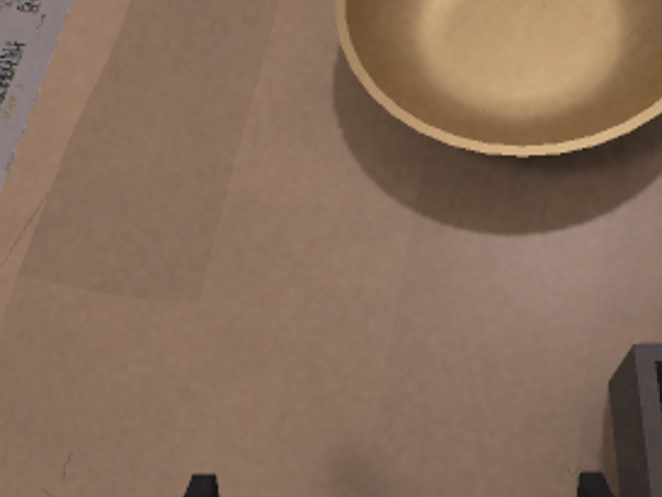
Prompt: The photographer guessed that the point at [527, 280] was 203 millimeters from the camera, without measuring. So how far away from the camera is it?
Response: 205 millimeters

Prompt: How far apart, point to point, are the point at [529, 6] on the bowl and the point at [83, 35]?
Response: 153 millimeters

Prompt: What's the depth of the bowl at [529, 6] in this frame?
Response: 238 millimeters

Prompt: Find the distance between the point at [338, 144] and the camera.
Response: 235 millimeters

